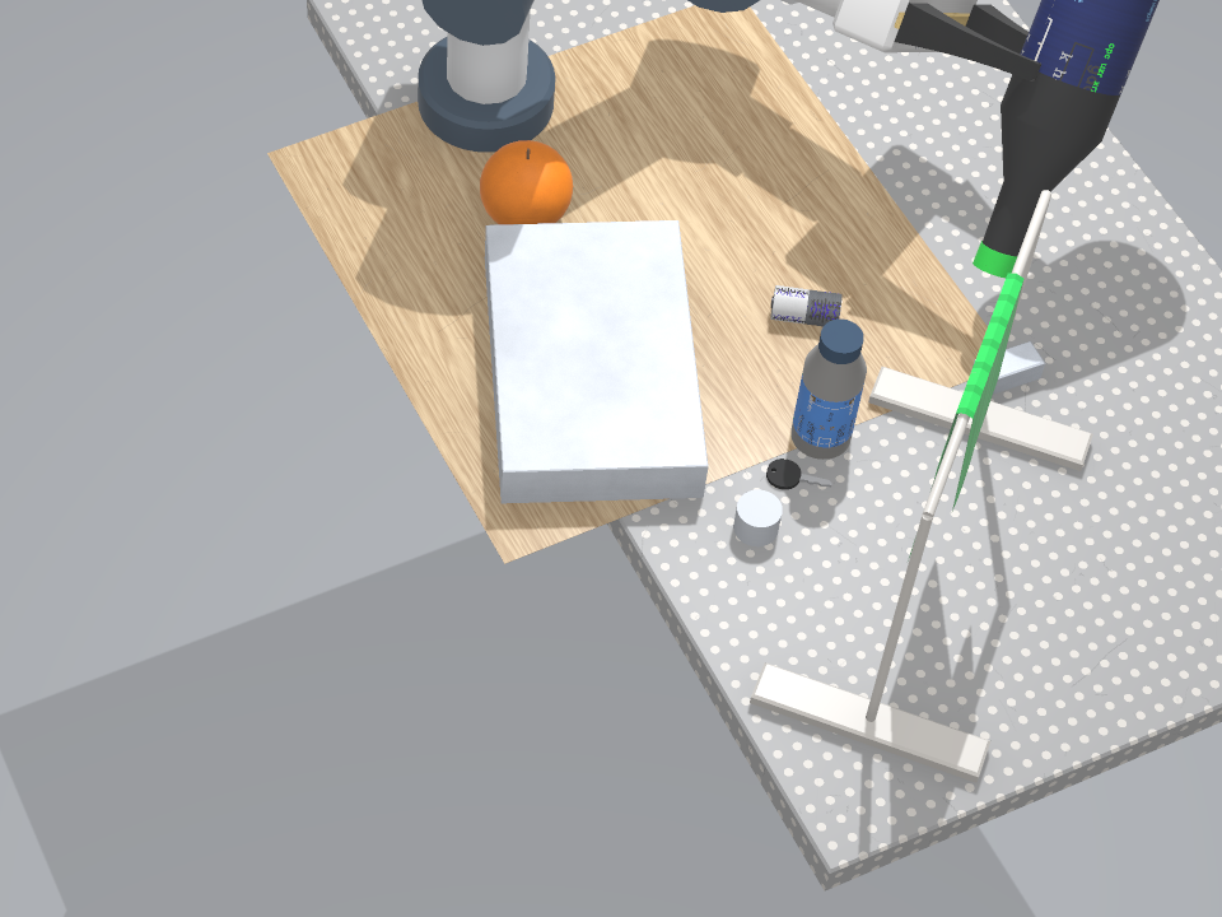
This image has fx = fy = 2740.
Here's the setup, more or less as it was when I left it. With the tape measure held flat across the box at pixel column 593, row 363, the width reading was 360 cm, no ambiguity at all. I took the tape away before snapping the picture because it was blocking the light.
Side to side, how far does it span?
Roughly 15 cm. The 360 cm figure must have the wrong number or unit.
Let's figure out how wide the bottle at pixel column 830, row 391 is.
4 cm, roughly.
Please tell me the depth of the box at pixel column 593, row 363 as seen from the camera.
199 cm.
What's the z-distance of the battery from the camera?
204 cm, roughly.
